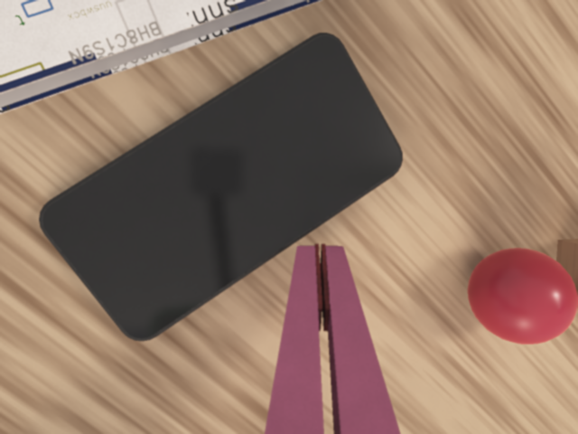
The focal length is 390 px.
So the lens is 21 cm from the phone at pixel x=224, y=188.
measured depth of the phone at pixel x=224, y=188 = 21 cm
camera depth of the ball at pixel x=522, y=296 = 21 cm
